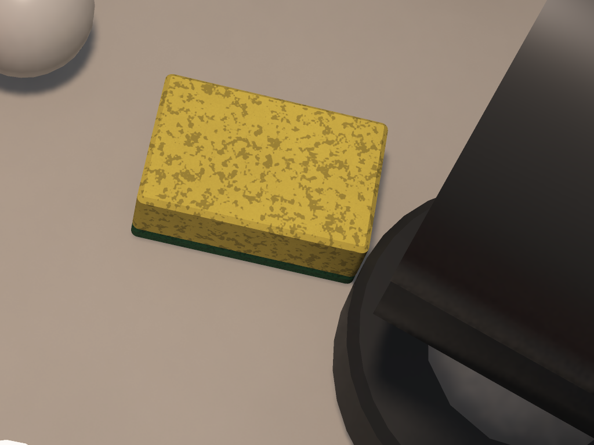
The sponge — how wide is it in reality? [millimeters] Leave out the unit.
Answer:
90
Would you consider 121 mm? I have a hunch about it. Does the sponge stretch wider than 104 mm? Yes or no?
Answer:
no
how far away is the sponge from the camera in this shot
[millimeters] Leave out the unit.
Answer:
614
